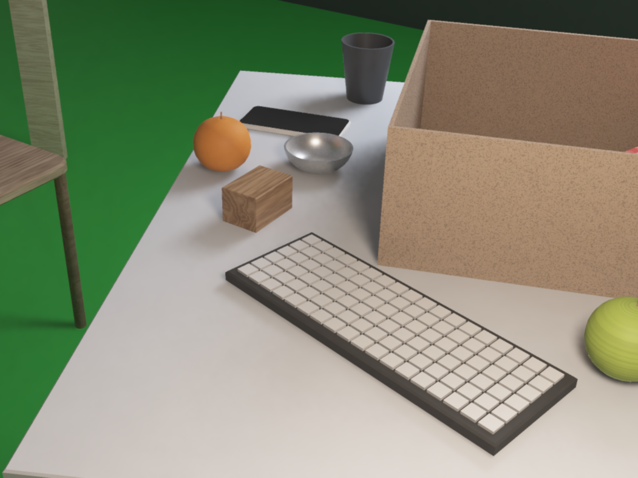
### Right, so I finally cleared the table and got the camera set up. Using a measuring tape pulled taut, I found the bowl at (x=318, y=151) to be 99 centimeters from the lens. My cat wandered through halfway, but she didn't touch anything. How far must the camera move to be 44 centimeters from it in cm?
55 centimeters

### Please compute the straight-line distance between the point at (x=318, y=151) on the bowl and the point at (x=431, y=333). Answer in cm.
36.4 centimeters

